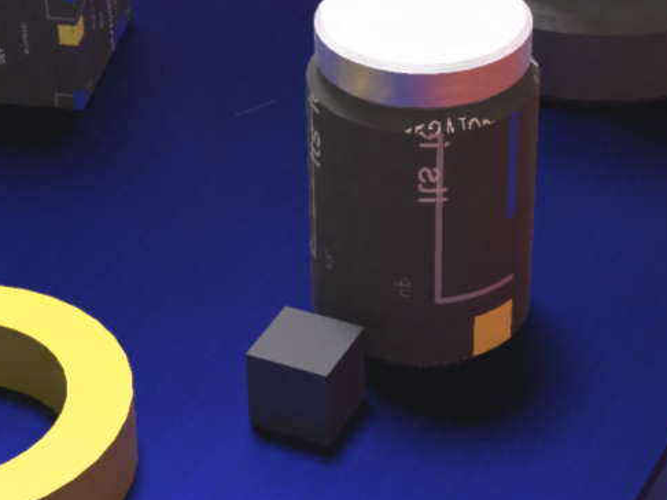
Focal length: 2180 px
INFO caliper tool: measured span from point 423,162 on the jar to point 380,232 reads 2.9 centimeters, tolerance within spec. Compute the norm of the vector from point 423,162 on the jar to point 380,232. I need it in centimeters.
2.9 centimeters
